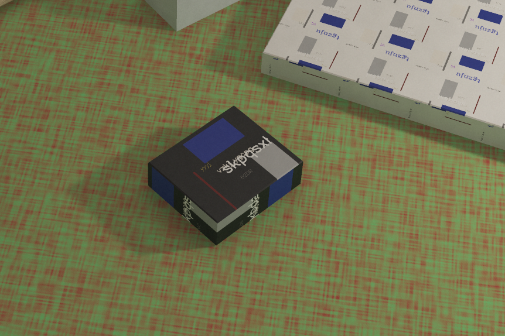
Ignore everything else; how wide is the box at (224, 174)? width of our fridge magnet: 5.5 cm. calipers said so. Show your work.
Distance ≈ 90.5 cm
Edge pixels: (175, 209), (273, 137)
Apparent size = √((273 - 175)² + (209 - 137)²) = 122 px
Focal length ≈ 1310 px
Actual size = distance × apparent size / focal length = 90.5 × 122 / 1310 = 8.4 cm
